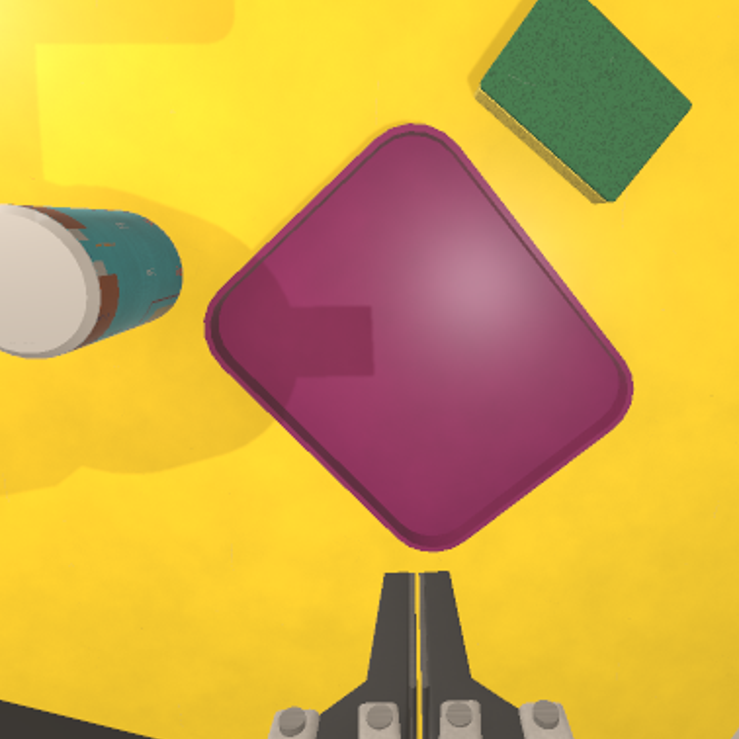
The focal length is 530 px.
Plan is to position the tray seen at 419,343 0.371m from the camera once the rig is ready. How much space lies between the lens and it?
0.378m

